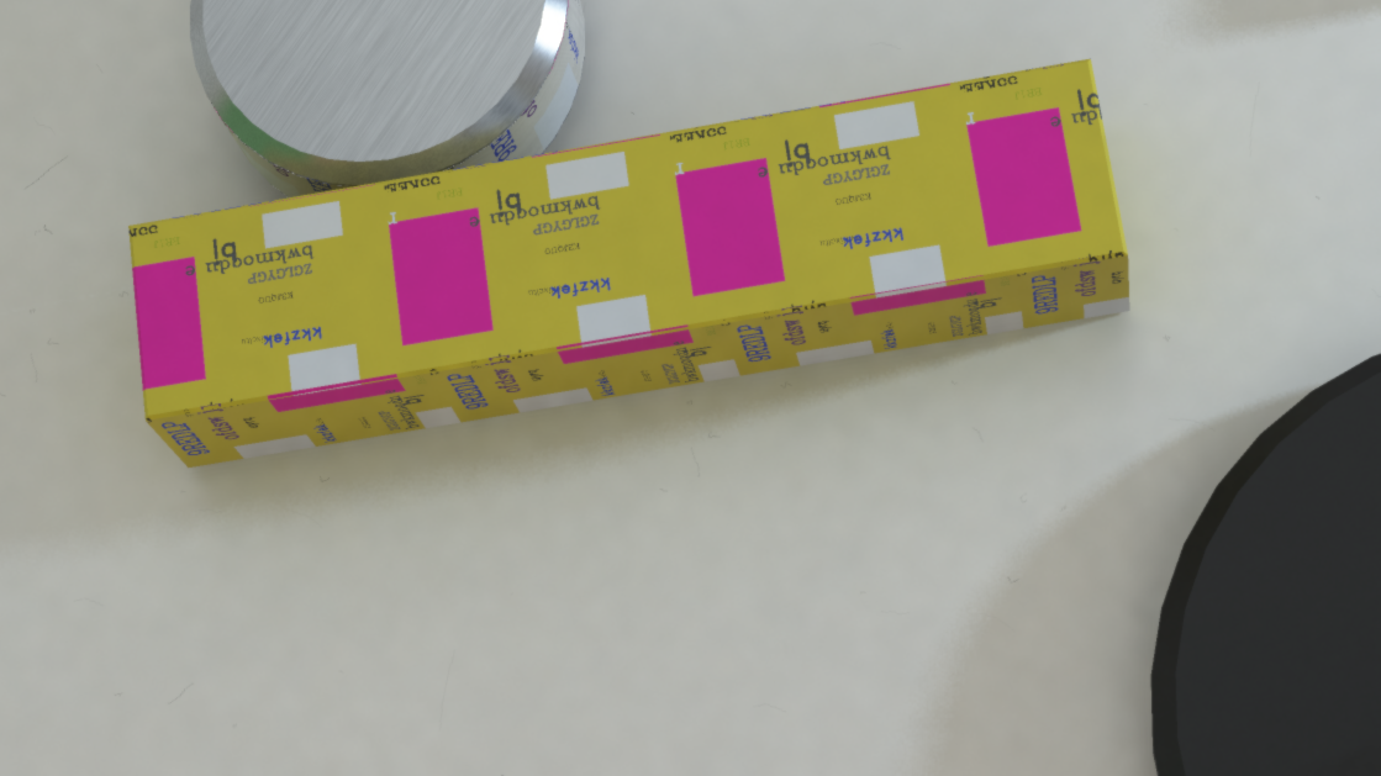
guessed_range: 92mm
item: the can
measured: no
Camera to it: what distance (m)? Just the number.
0.799
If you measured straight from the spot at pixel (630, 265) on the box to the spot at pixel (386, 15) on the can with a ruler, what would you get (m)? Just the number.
0.082
